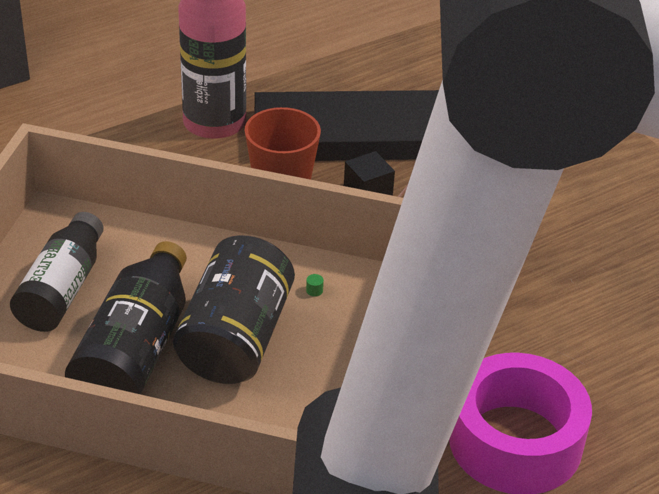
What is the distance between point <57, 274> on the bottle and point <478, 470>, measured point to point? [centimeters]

~39.6 cm

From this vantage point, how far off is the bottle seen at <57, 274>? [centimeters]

~118.3 cm

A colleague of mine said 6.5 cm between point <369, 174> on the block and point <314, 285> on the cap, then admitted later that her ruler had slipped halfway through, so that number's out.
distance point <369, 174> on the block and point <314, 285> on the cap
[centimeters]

~14.8 cm

